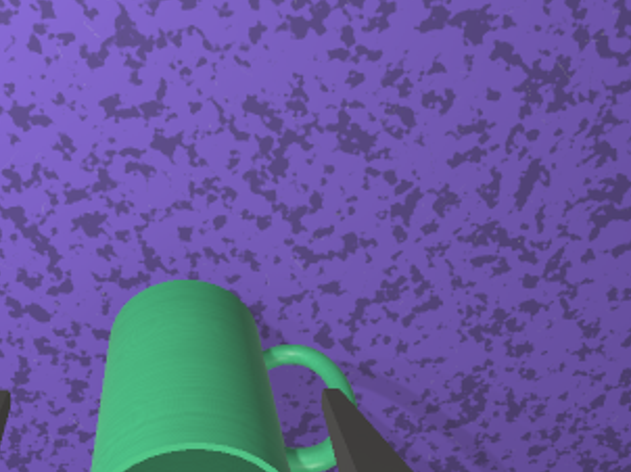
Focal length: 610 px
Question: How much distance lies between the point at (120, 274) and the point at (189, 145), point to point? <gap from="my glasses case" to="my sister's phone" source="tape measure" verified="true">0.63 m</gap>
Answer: About 0.083 m

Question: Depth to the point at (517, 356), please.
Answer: About 0.403 m

